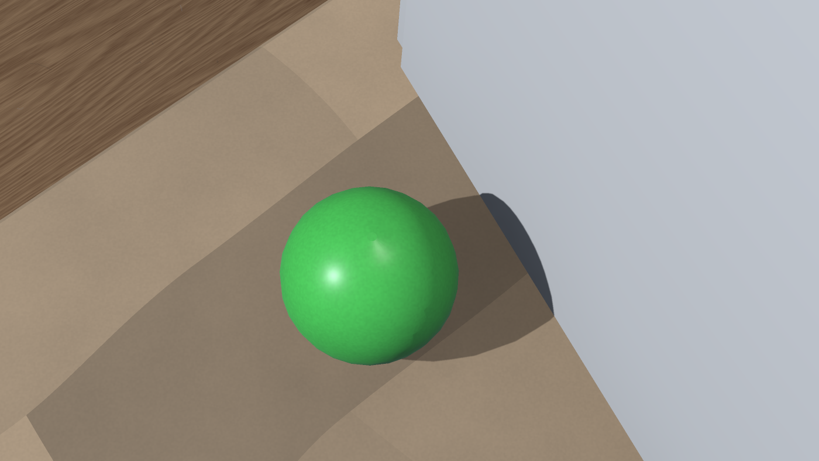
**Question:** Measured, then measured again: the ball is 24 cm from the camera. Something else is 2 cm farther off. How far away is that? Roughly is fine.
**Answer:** 26 cm

